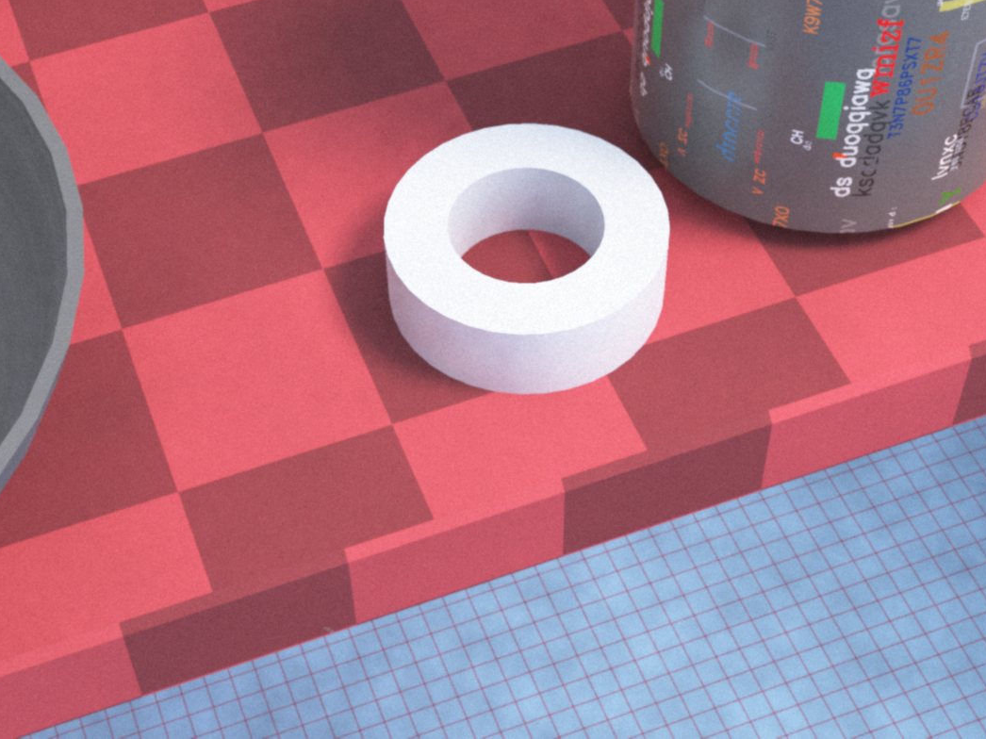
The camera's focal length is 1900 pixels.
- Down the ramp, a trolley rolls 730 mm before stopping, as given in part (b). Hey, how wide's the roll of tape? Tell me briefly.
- The roll of tape: about 56 mm.
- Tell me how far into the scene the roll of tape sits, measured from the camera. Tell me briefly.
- 369 mm, roughly.
